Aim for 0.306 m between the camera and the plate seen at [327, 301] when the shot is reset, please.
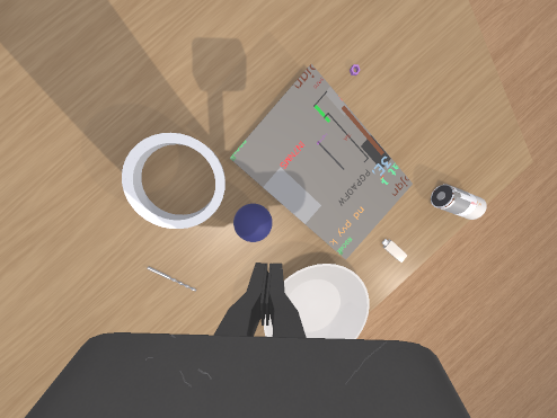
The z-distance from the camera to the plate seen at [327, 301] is 0.327 m.
